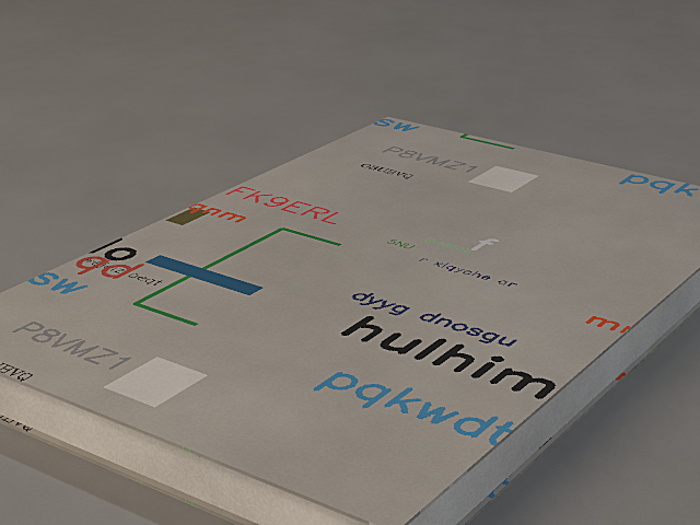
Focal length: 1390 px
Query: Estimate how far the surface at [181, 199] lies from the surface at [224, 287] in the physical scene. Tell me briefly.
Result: About 11.5 centimeters apart.
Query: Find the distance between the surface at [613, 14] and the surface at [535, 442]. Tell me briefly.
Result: approx 47.6 centimeters
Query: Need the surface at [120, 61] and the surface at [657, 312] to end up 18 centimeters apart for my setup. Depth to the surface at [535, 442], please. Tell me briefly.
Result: 35.5 centimeters or so.
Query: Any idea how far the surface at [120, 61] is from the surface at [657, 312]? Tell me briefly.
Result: It's about 36.5 centimeters.
